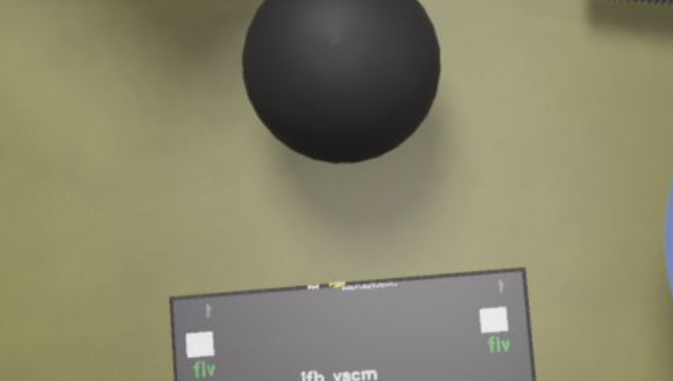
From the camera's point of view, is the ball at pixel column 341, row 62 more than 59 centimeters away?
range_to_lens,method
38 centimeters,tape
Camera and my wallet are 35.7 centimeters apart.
No.
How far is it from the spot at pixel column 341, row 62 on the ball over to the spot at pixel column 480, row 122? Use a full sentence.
Taking depth into account, the spot at pixel column 341, row 62 on the ball and the spot at pixel column 480, row 122 are 8.8 centimeters apart.
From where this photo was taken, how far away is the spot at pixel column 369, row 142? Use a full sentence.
The camera sees the spot at pixel column 369, row 142 at a depth of 39.7 centimeters.
